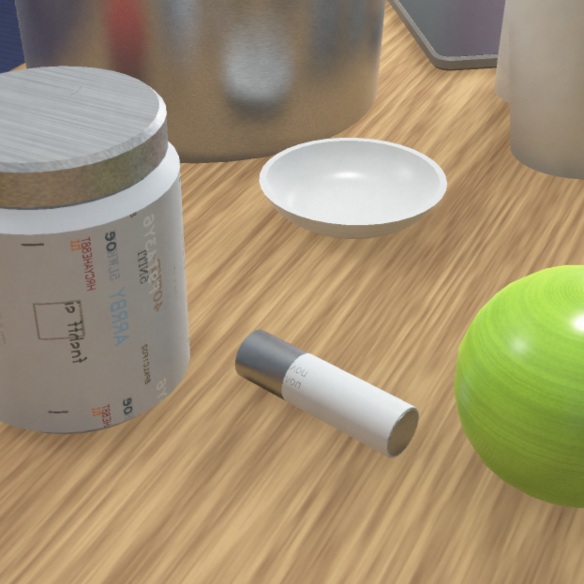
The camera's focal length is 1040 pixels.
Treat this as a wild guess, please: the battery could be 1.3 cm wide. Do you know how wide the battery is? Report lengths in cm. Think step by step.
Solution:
Distance: about 34.3 cm
Edges: (313, 416), (338, 368)
Size in the image = sqrt((338 - 313)^2 + (416 - 368)^2) = 54 px
Actual size = distance * size in the image / focal length = 34.3 * 54 / 1040 = 1.8 cm
